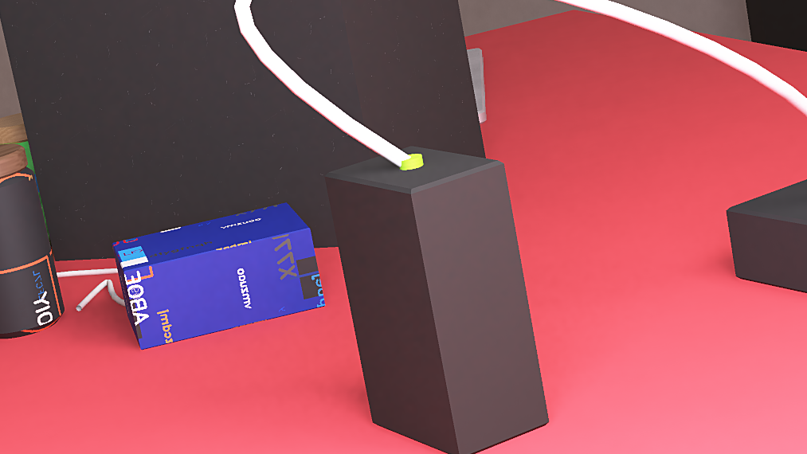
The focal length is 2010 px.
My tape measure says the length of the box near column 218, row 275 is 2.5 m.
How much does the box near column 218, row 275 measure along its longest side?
About 0.13 m, going by the photo. Is 2.5 m a typo?
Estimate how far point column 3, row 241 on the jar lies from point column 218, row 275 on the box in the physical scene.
0.17 m
